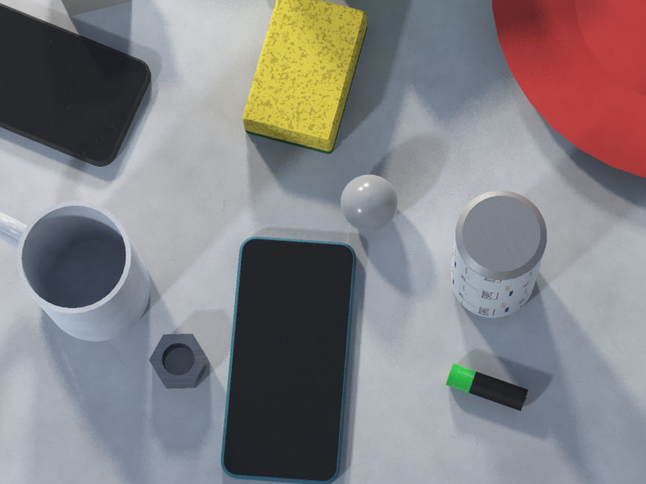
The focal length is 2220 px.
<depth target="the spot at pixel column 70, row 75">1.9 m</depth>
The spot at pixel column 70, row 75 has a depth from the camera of 1.9 m.
